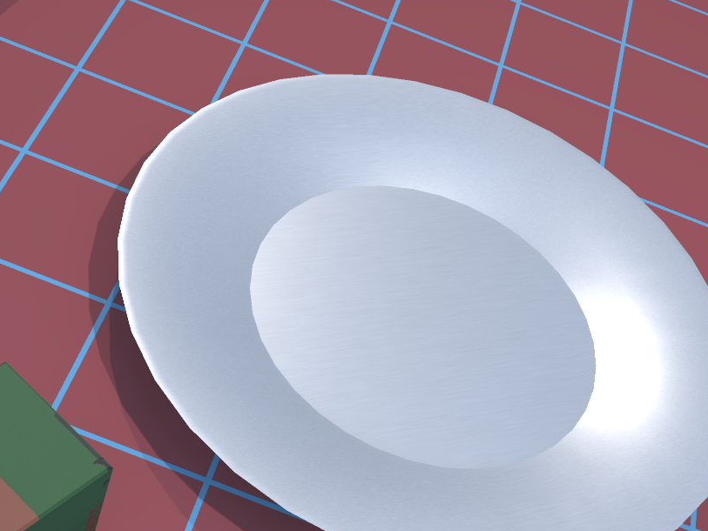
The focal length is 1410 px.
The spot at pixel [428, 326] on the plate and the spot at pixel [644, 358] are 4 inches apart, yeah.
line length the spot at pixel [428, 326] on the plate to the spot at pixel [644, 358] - 4 inches.
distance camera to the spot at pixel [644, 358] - 25 inches.
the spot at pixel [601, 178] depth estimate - 28 inches.
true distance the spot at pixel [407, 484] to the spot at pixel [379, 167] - 7 inches.
